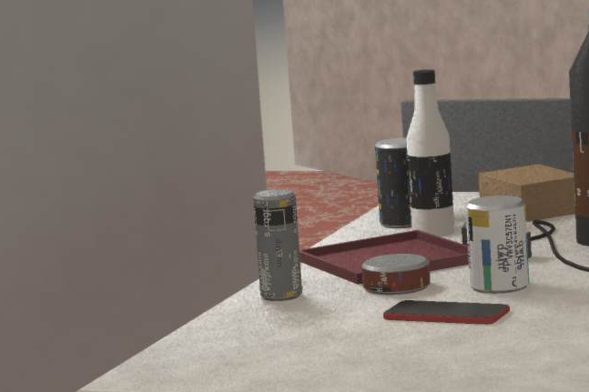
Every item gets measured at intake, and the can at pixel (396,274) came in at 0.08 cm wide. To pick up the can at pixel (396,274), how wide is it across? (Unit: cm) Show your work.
0.08 cm can't be right, so I'll go by the picture.
Depth ≈ 258.2 cm
Endpoints: (362, 274), (429, 274)
Span in pixels = 429 - 362 = 67 px
Focal length ≈ 2060 px
True span = depth * span in pixels / focal length = 258.2 * 67 / 2060 = 8.4 cm
